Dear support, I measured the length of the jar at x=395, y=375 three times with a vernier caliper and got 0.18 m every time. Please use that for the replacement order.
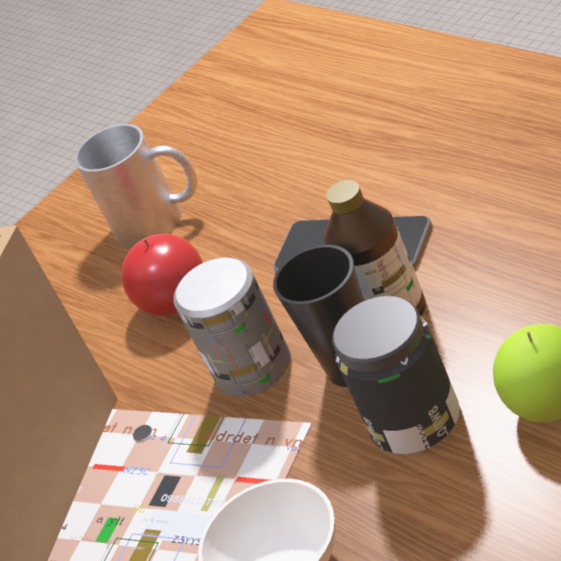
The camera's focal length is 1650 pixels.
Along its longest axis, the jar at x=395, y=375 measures 0.18 m.
